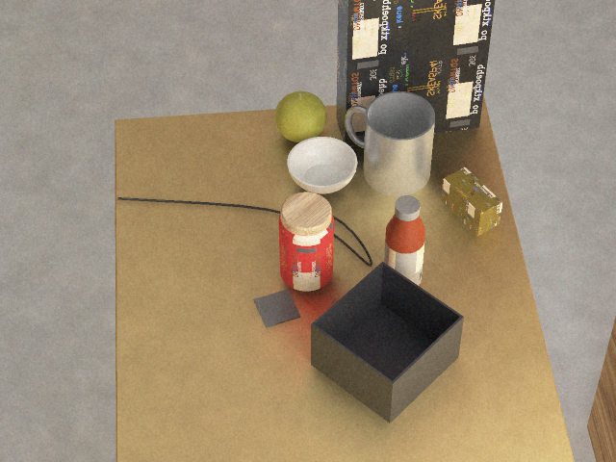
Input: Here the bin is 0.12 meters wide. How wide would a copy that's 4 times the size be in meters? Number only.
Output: 0.48
